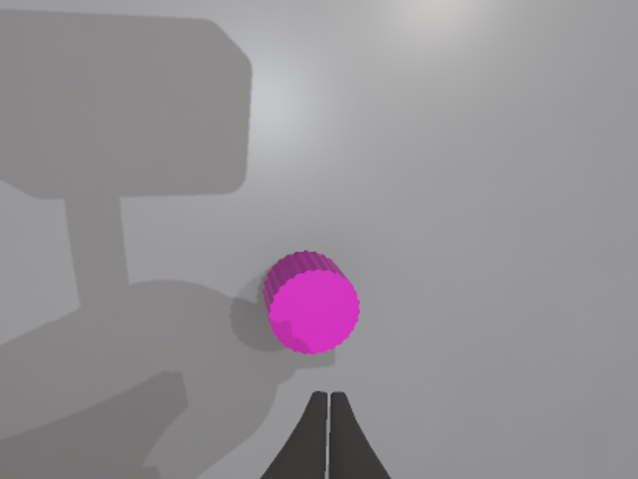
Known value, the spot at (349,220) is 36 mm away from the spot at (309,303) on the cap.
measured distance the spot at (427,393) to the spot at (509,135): 111 mm
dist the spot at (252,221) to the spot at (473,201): 84 mm
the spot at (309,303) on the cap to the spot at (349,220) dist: 36 mm
